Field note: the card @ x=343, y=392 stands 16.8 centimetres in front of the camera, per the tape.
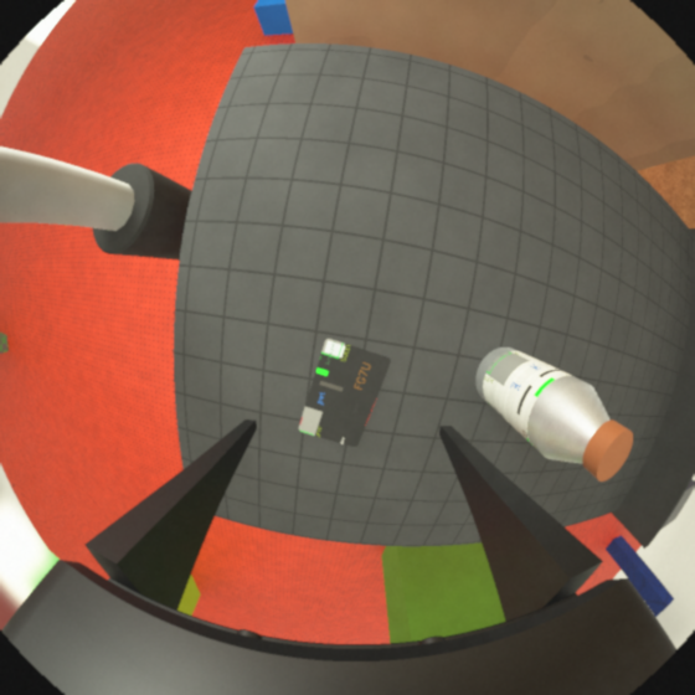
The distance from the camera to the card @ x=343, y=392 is 16.8 centimetres.
